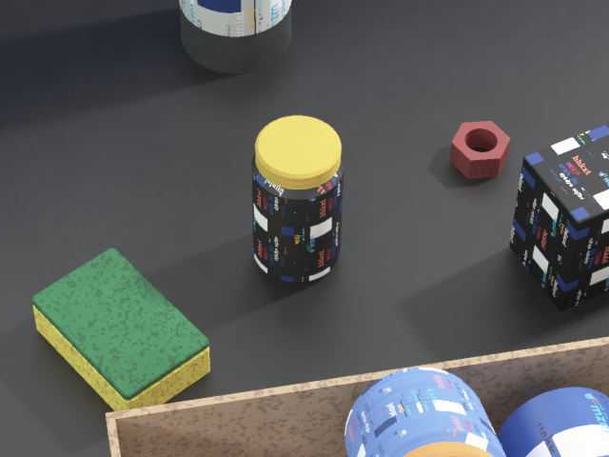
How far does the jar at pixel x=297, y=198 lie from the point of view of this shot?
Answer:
Looks like 1155 millimetres.
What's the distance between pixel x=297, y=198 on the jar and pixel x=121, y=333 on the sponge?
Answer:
Around 148 millimetres, point to point.
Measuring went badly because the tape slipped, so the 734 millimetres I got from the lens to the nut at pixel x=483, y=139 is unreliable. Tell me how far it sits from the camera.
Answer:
Around 1309 millimetres.
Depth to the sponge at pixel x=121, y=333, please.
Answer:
Maybe 1155 millimetres.
